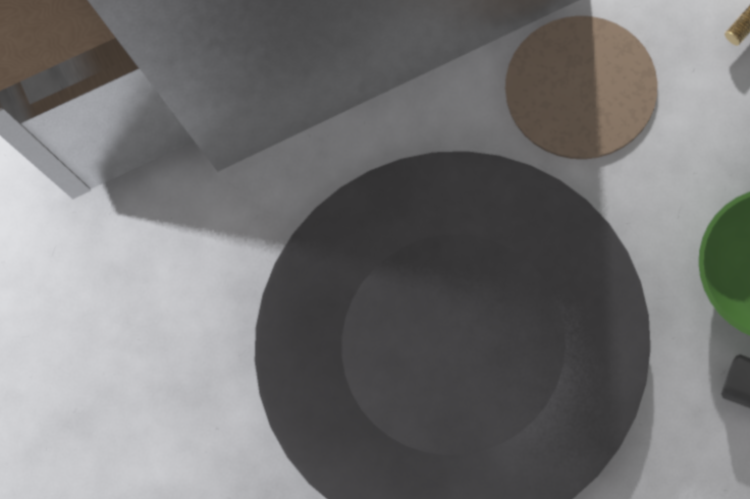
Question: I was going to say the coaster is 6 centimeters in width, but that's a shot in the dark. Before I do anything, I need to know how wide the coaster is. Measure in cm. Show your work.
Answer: Distance ≈ 83.5 cm
Opposite edges: (505, 87), (656, 87)
Size in pixels = 656 − 505 = 151 px
Focal length ≈ 1360 px
Real size = distance × size in pixels ÷ focal length = 83.5 × 151 ÷ 1360 = 9.3 cm
